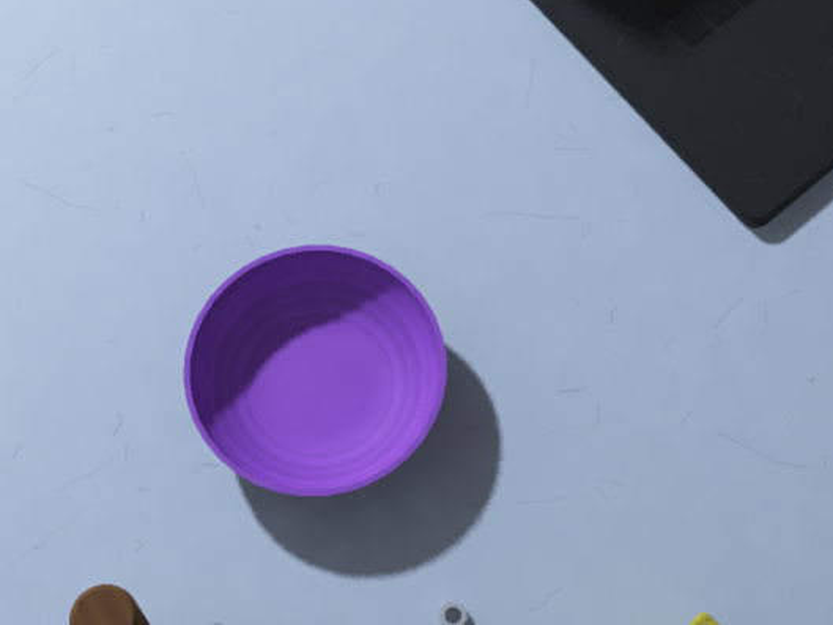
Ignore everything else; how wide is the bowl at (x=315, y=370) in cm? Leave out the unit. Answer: 13
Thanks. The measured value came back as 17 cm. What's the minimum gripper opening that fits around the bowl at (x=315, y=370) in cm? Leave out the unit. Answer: 17
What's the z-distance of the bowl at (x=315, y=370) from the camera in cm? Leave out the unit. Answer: 169
